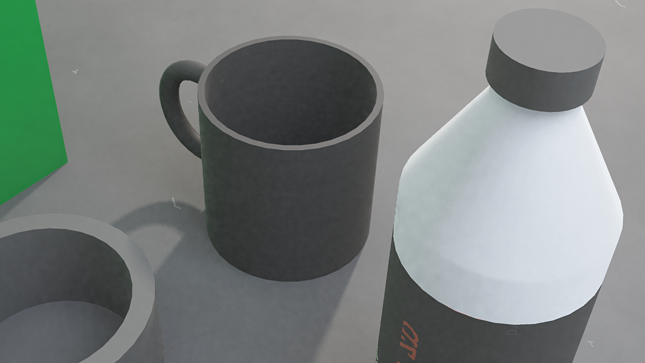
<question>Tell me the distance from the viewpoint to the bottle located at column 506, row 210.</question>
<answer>The camera is 10.1 inches from the bottle located at column 506, row 210.</answer>
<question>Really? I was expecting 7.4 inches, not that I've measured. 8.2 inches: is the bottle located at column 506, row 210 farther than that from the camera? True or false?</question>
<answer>true</answer>
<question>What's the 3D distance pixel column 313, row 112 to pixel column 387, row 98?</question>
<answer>3.5 inches</answer>
